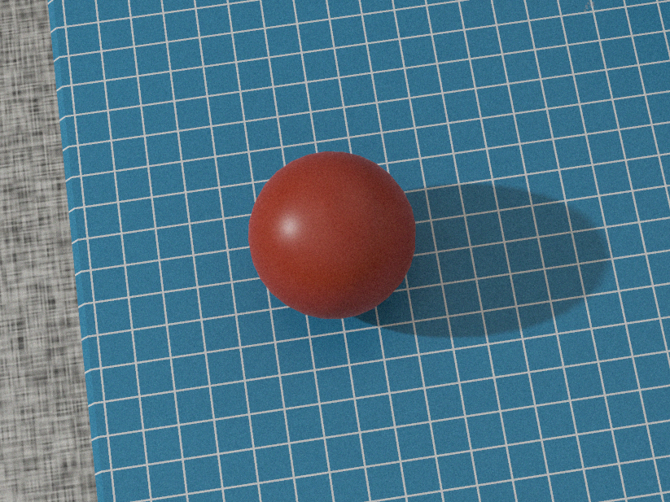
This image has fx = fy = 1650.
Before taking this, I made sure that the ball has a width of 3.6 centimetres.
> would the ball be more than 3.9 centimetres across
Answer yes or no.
No.
